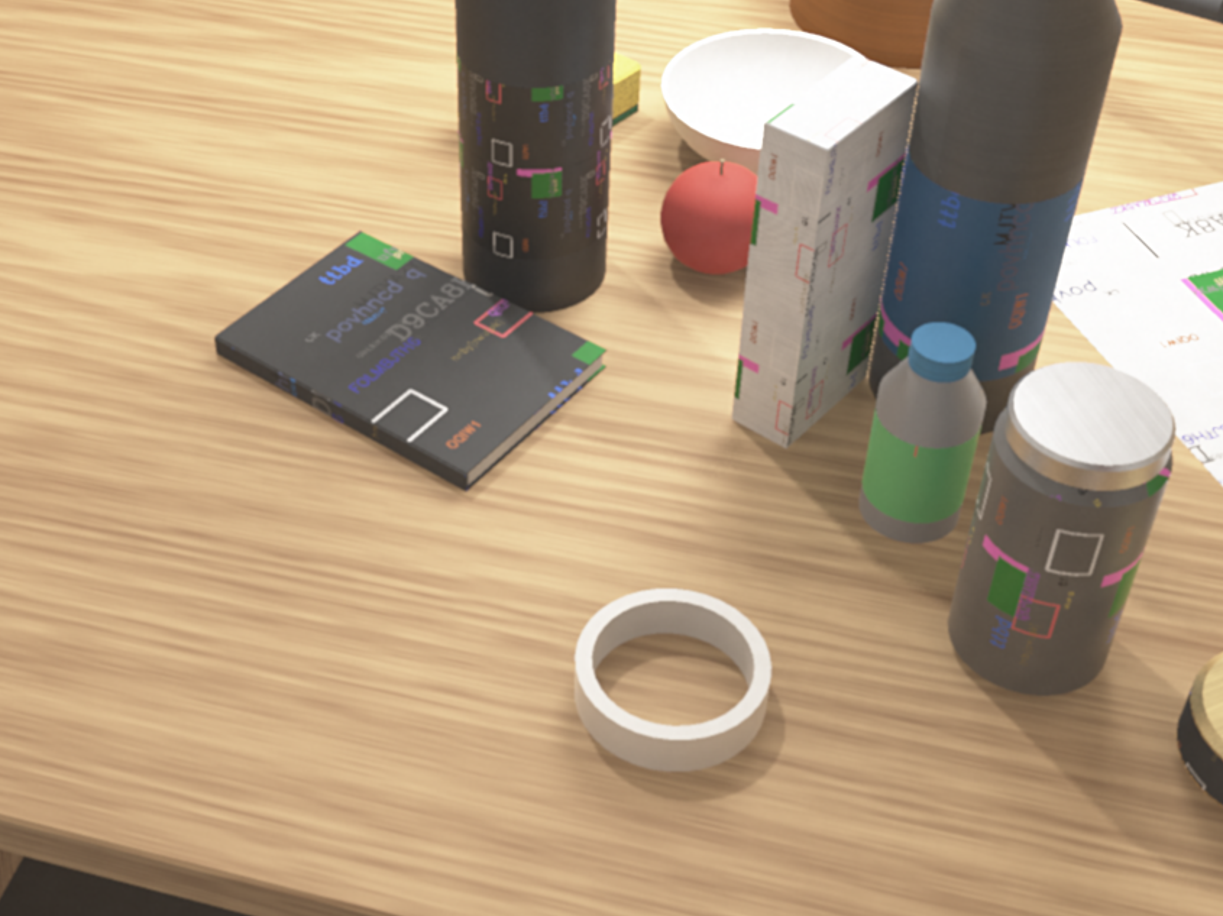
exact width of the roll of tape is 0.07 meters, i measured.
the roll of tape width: 0.07 meters
